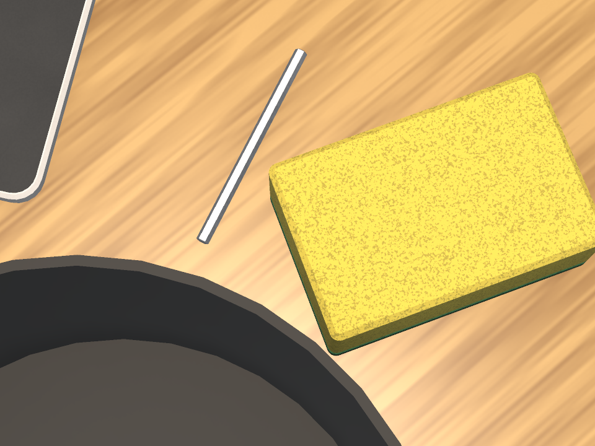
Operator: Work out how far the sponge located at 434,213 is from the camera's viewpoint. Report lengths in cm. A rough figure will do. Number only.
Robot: 47
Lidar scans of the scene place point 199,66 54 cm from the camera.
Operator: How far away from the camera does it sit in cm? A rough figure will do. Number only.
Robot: 54
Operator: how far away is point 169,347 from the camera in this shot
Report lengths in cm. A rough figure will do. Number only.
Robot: 51
